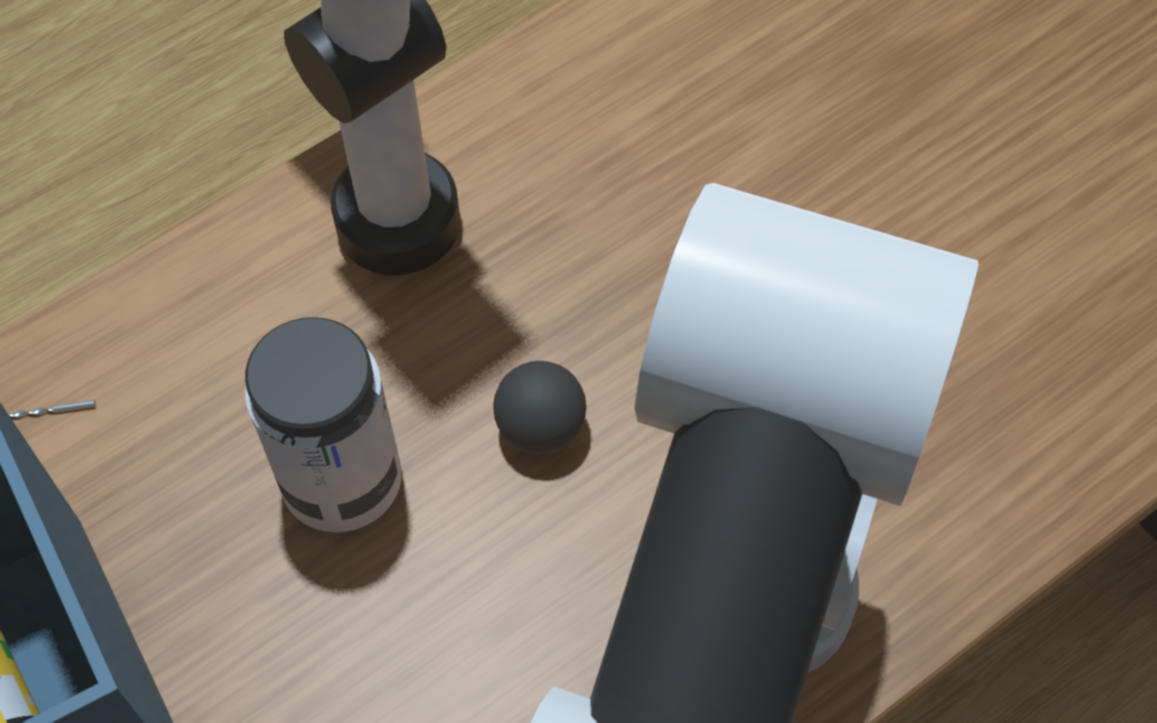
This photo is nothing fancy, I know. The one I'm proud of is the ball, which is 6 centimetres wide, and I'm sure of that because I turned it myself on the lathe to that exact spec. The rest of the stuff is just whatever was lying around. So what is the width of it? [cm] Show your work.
True size: about 6.0 cm (as stated)
Answer: 6.0 cm
